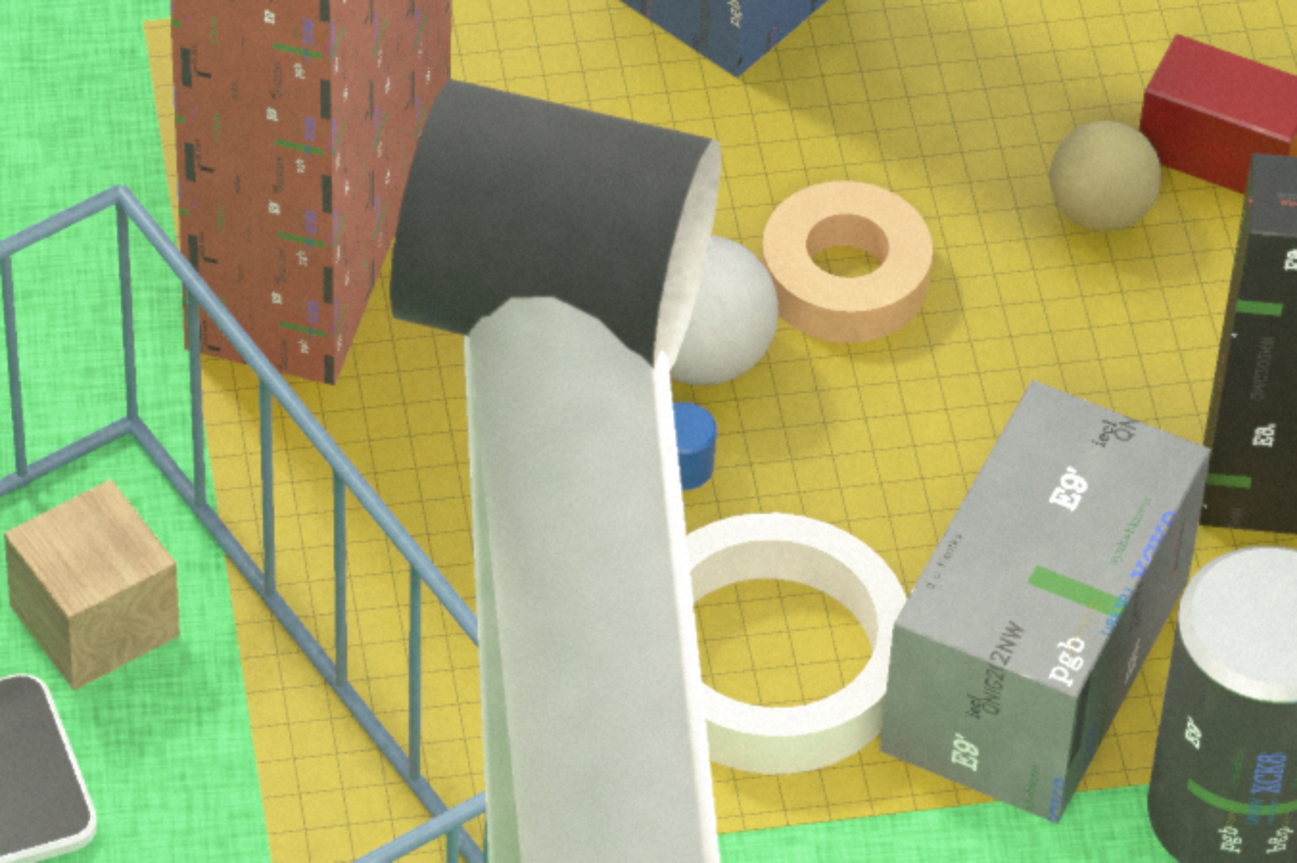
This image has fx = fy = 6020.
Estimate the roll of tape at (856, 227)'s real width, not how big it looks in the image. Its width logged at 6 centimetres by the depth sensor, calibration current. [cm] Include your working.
Physical size ≈ 6.0 cm (from the question)
No estimate is needed, so the answer is 6.0 cm.
